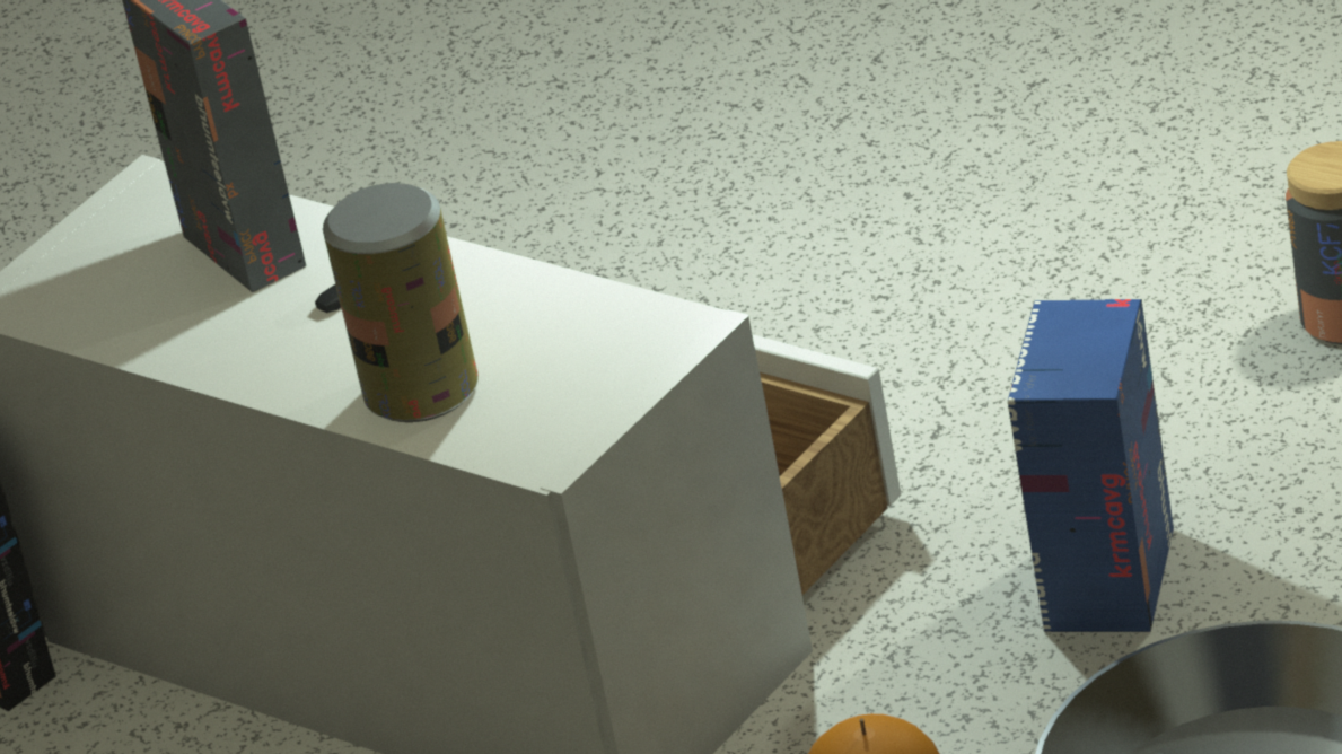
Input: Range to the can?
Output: That's 2.99 m.
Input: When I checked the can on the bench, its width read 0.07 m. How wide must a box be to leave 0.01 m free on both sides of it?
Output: That would be 0.09 m.
